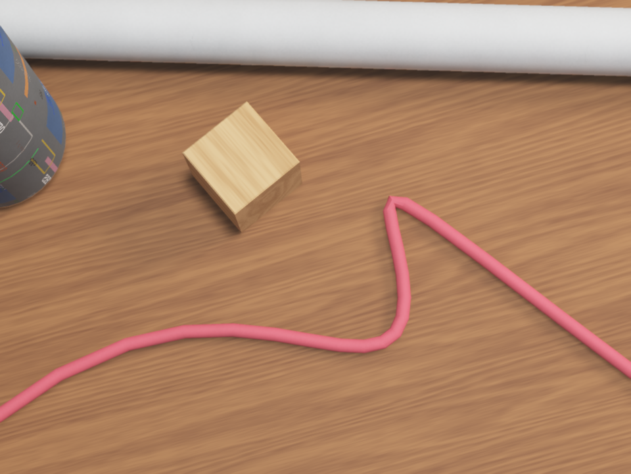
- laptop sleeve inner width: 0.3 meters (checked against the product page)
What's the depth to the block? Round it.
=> 0.4 meters
